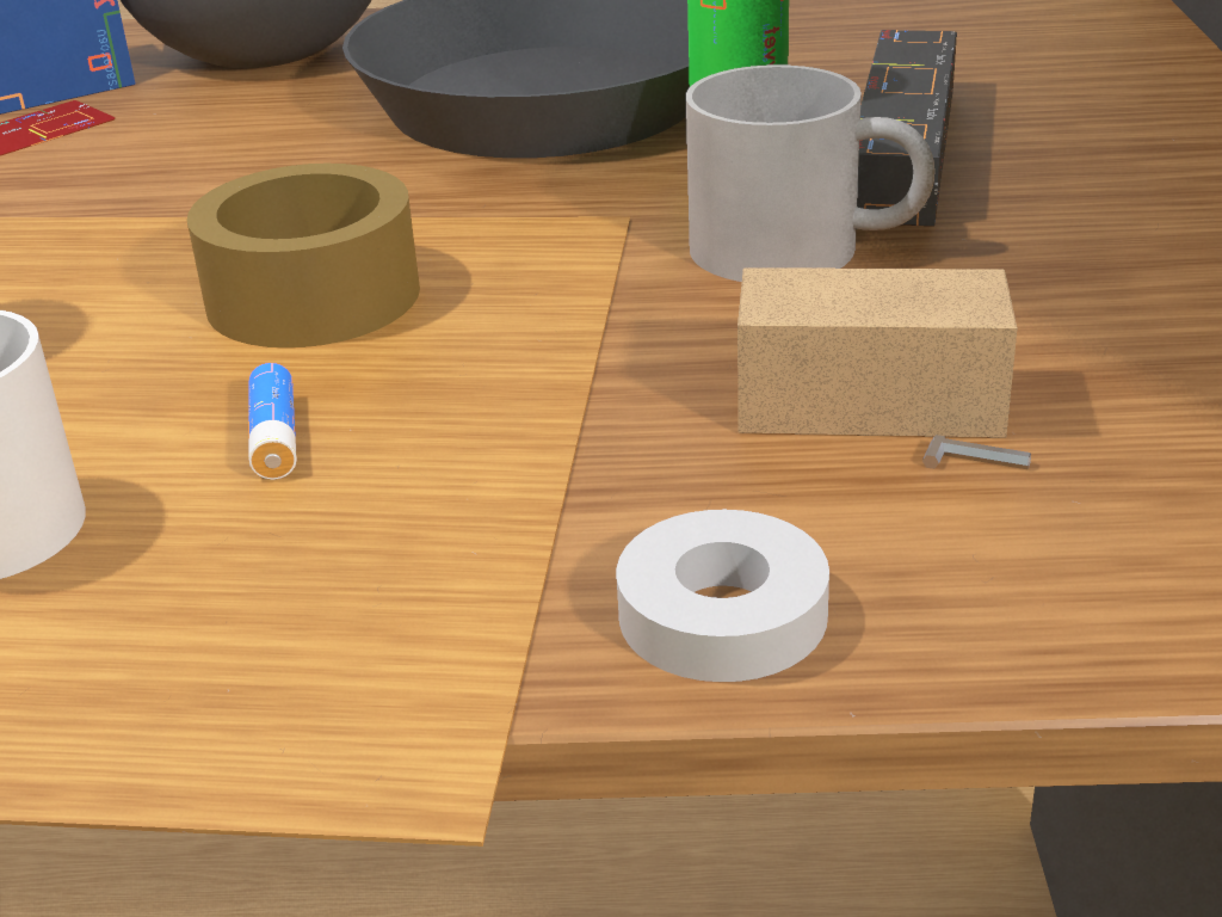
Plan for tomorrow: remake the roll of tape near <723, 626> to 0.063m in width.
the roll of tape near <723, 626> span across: 0.069m
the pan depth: 1.041m
